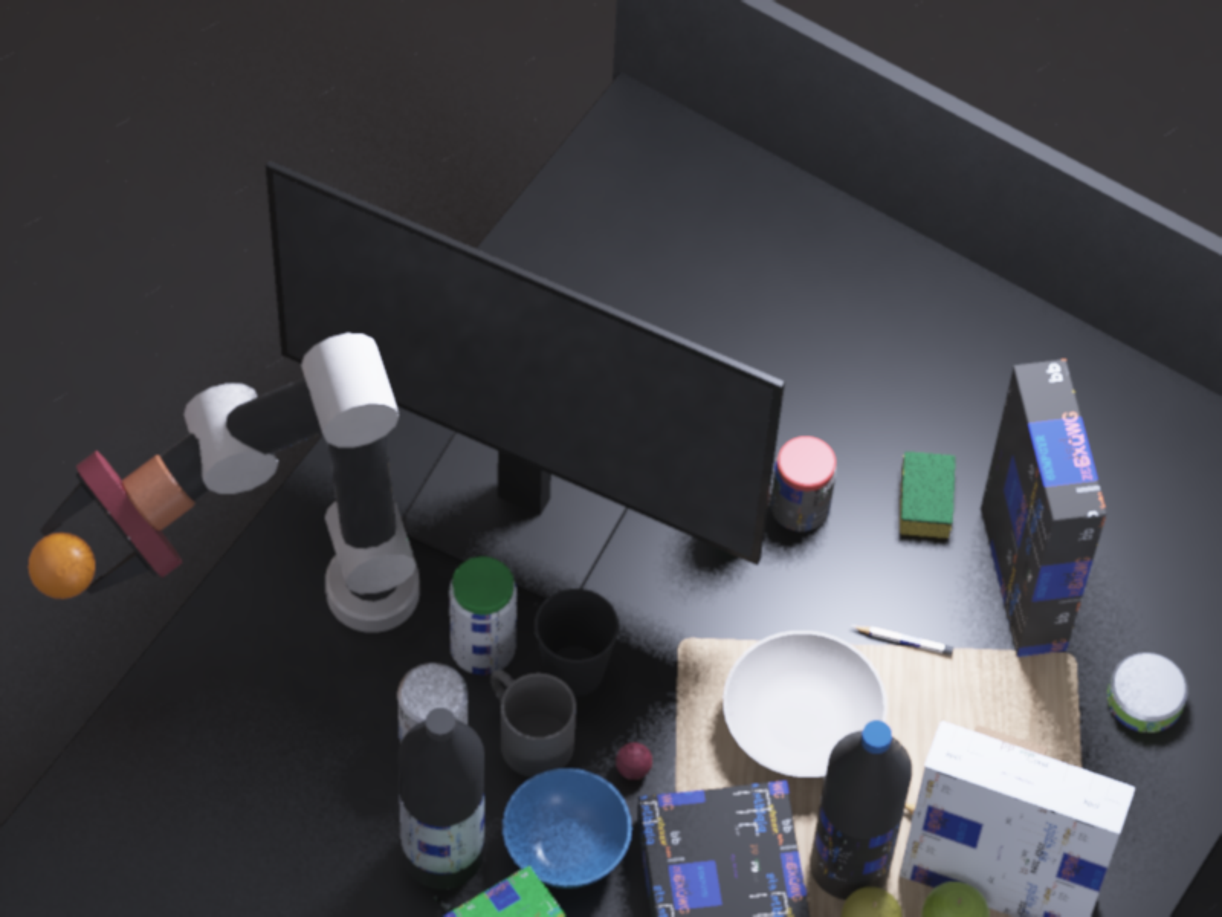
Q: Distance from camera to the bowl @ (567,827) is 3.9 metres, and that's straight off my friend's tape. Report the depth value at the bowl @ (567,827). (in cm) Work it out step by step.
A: Distance from the camera = 390.0 cm (your figure)
There's nothing to calculate: the depth is 390.0 cm.
